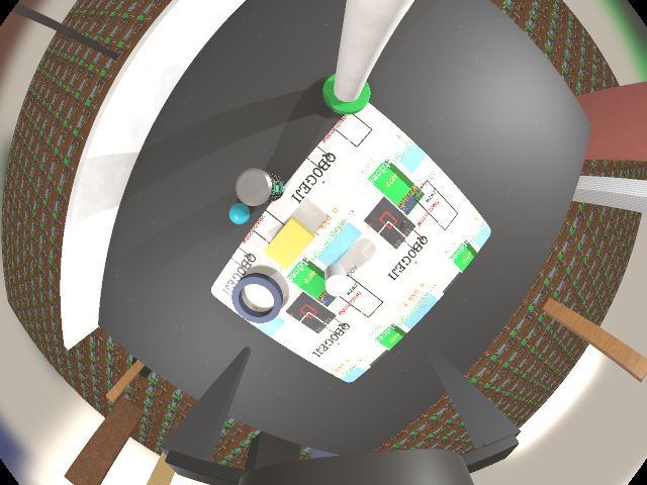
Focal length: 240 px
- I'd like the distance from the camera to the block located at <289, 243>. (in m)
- 0.43 m
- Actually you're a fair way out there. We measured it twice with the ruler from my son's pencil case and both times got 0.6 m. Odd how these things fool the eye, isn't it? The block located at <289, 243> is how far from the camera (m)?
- 0.6 m
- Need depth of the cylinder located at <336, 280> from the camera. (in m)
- 0.58 m
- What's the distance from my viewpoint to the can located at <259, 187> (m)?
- 0.44 m
